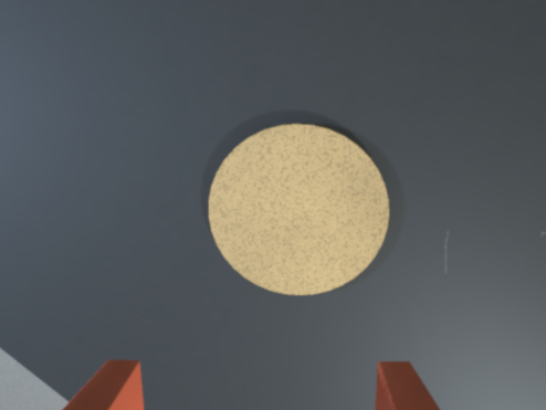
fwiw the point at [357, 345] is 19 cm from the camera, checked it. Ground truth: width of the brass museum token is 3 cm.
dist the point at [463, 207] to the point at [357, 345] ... 8 cm
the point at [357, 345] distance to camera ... 19 cm
